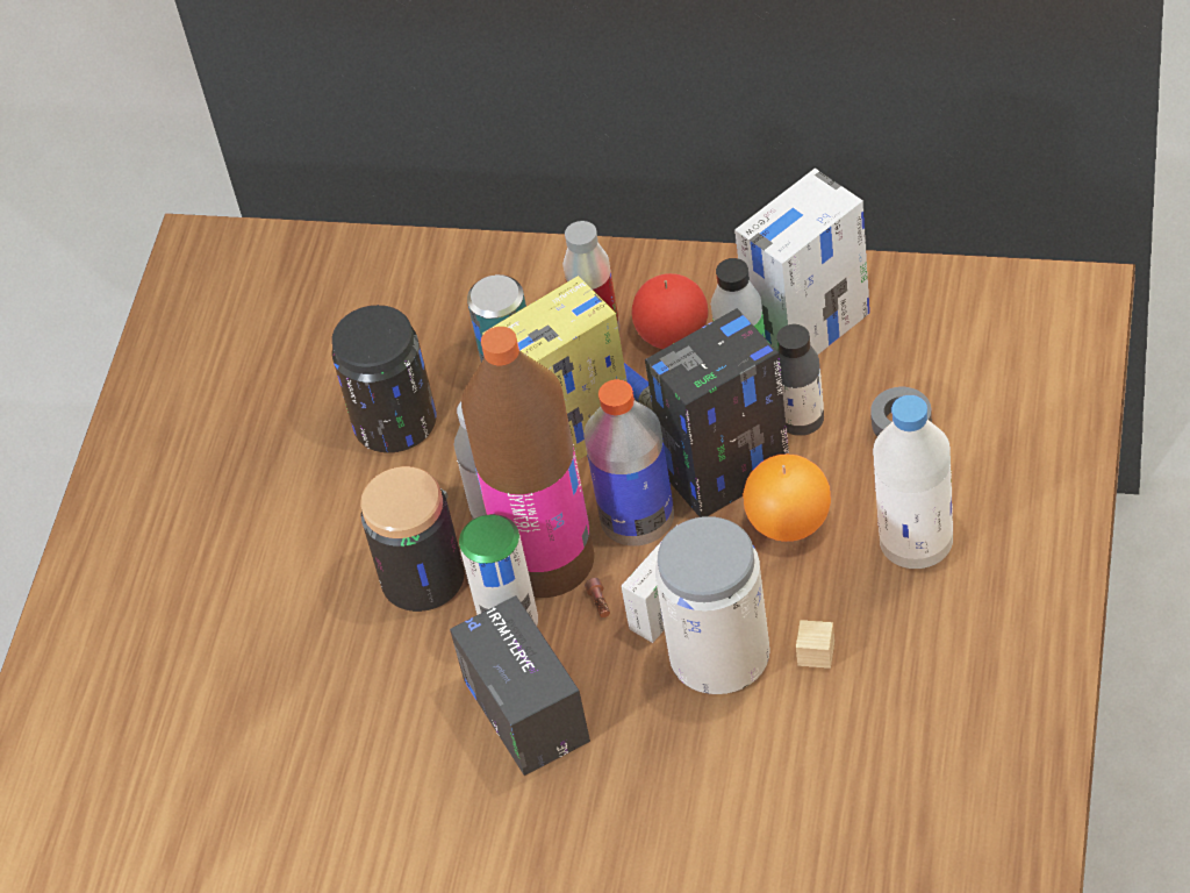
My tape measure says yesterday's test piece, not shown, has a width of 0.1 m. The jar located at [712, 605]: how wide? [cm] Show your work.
Depth ~ 247.0 cm
Edges: (661, 611), (762, 599)
Size in pixels = sqrt((762 - 661)**2 + (611 - 599)**2) = 102 px
Focal length ~ 2890 px
Real size = depth * size in pixels / focal length = 247.0 * 102 / 2890 = 8.7 cm
